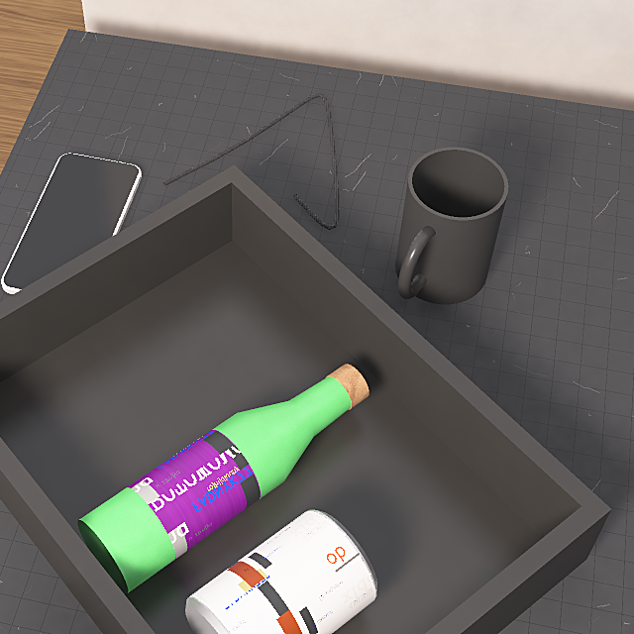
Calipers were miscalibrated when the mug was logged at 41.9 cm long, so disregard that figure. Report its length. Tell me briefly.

Around 12.7 cm, longest side.

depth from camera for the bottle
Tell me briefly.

85.2 cm from the camera.

